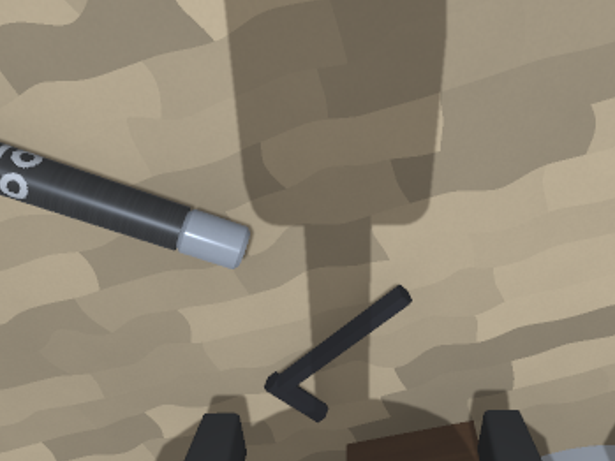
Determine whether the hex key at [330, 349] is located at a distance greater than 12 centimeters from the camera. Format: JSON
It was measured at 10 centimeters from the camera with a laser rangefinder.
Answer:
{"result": false}
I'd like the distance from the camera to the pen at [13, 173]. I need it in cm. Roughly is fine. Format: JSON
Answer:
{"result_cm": 8}
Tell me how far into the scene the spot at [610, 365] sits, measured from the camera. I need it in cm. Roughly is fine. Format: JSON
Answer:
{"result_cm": 10}
